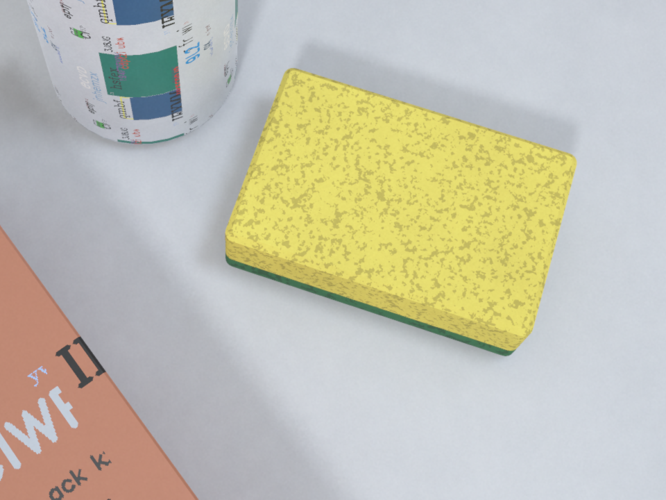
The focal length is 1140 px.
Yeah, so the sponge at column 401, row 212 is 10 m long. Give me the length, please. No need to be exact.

Roughly 10 centimeters. The 10 m figure must have the wrong number or unit.

